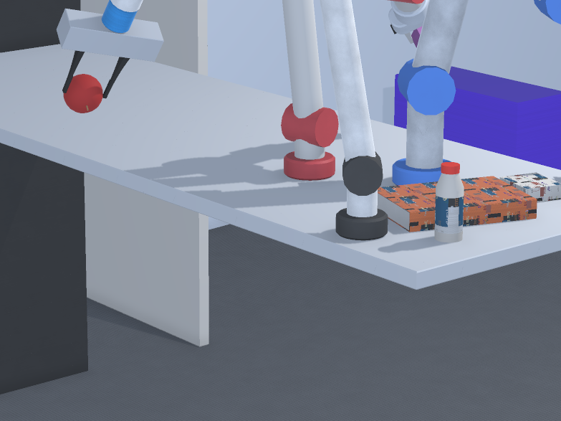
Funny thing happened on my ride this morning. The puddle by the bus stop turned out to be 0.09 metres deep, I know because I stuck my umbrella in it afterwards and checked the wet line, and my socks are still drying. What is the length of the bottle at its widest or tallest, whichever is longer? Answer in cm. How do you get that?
Depth ≈ 316.4 cm
Opposite edges: (448, 242), (450, 162)
Span in pixels = √((450 − 448)² + (242 − 162)²) = 80 px
Focal length ≈ 1970 px
Actual span = depth × span in pixels / focal length = 316.4 × 80 / 1970 = 12.8 cm
